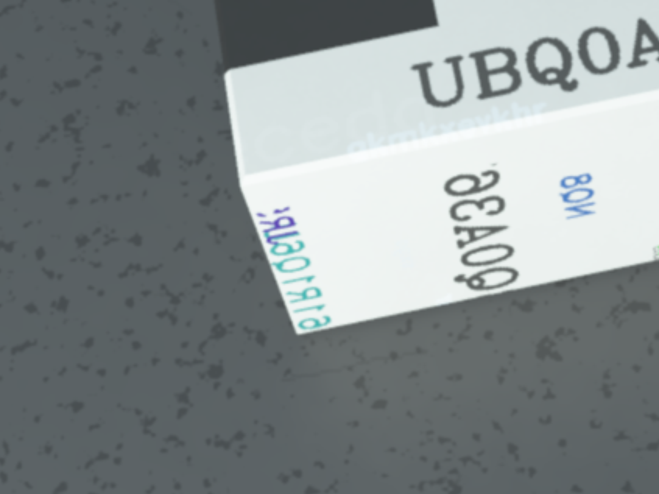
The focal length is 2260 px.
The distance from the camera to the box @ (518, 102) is 27 cm.
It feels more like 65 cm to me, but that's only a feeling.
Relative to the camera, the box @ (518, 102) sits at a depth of 27 cm.
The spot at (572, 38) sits 28 cm from the camera.
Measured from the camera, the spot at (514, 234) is 29 cm away.
